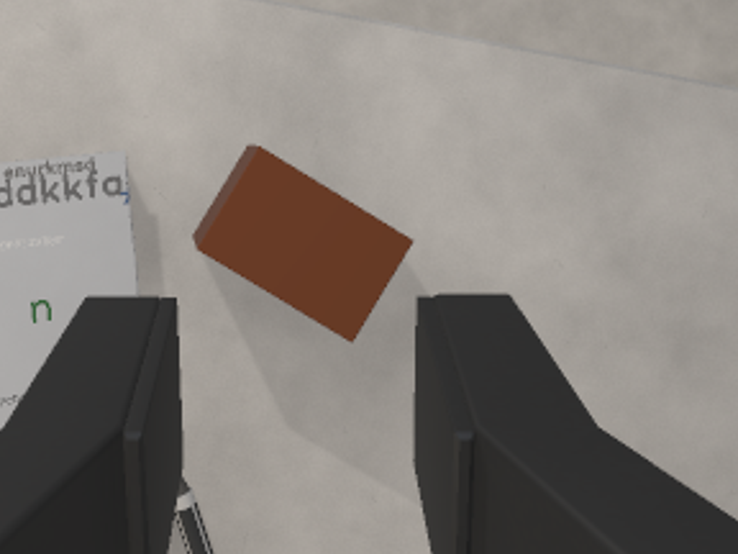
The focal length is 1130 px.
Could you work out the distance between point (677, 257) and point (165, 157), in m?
The 3D distance between point (677, 257) and point (165, 157) comes to 0.21 metres.
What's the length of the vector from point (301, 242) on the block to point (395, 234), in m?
In the real scene, point (301, 242) on the block and point (395, 234) are separated by 0.03 metres, point to point.
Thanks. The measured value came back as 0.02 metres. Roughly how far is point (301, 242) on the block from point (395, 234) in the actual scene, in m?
Taking depth into account, point (301, 242) on the block and point (395, 234) are 0.02 metres apart.
